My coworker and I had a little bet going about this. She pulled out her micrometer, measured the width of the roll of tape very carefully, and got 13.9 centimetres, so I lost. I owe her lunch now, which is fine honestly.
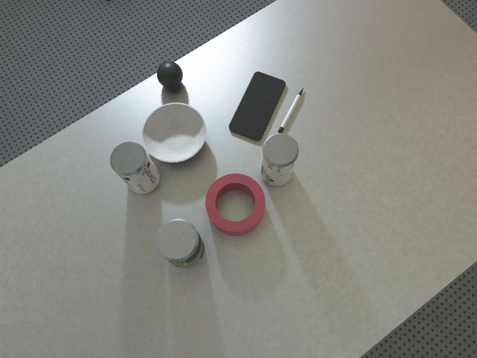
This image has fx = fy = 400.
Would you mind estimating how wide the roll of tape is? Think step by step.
True size = 13.9 cm, as given
Answer: 13.9 cm
